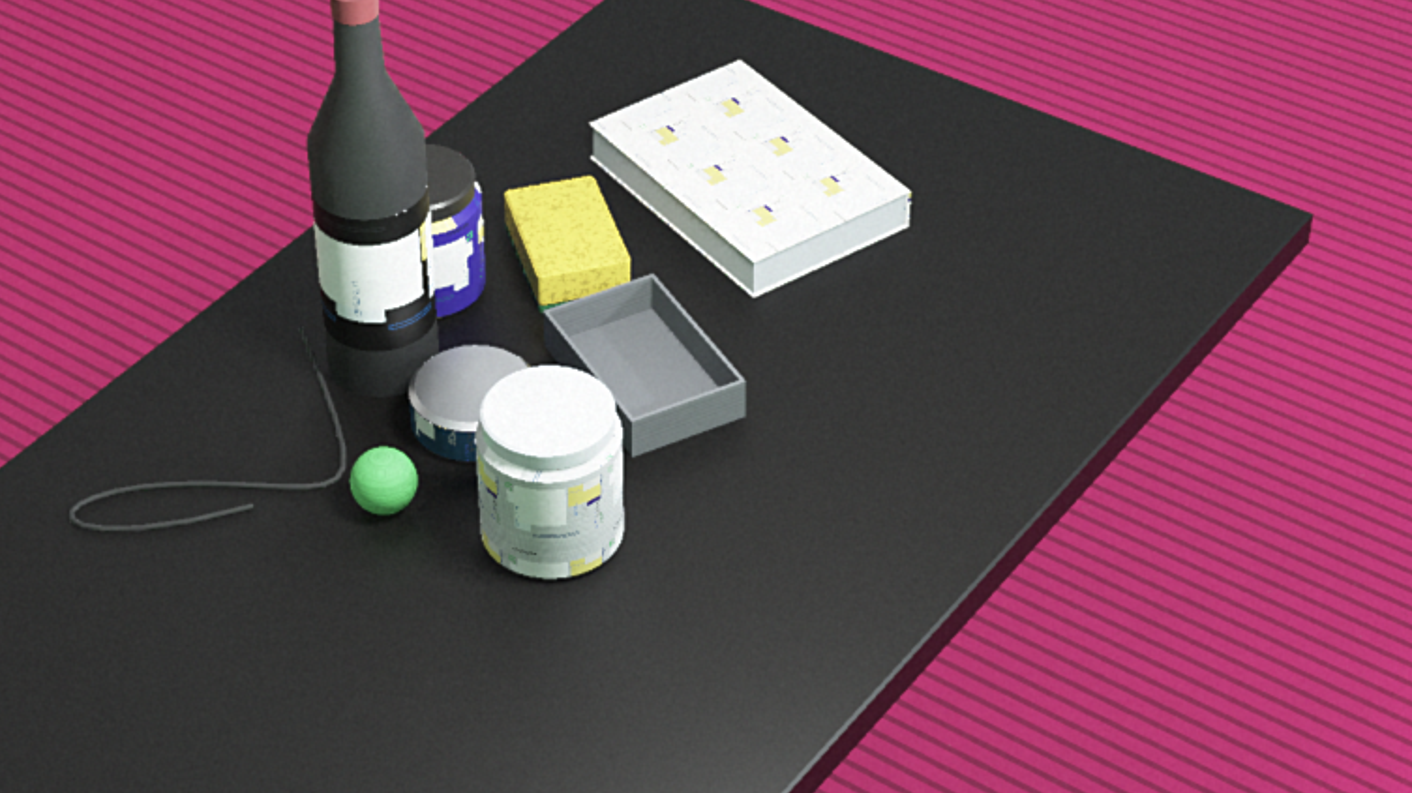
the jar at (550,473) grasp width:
9 cm
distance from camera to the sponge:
208 cm
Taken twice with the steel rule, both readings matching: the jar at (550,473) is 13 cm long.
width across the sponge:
7 cm
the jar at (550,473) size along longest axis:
13 cm
